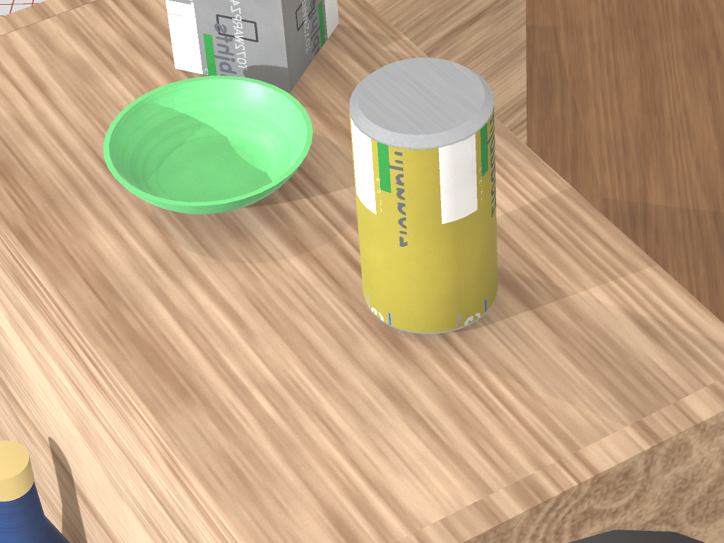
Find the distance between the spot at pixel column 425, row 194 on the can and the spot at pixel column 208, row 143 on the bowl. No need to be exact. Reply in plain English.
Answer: Close to 21 cm.
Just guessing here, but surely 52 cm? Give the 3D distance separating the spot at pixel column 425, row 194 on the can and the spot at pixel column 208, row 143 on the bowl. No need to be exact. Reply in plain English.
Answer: Straight line: 21 cm.
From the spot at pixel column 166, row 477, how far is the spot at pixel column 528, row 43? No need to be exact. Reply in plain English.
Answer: It's about 90 cm.
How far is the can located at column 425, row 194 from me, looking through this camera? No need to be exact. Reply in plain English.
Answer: I'd say 98 cm.
